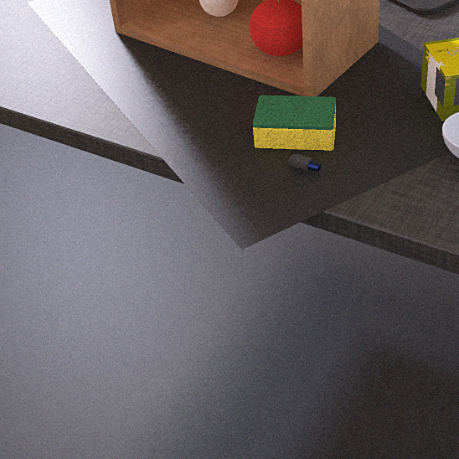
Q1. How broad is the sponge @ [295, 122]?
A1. Roughly 2.5 in

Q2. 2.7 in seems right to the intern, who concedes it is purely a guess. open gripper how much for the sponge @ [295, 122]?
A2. Roughly 2.5 in

